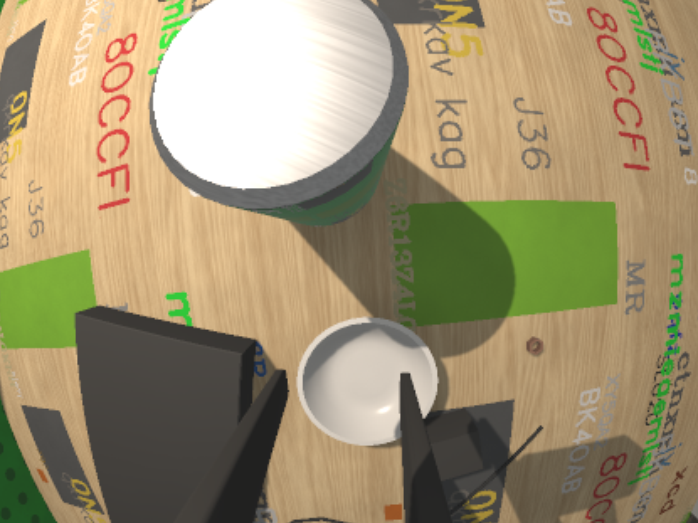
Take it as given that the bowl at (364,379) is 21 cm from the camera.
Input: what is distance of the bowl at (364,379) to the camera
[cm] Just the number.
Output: 21
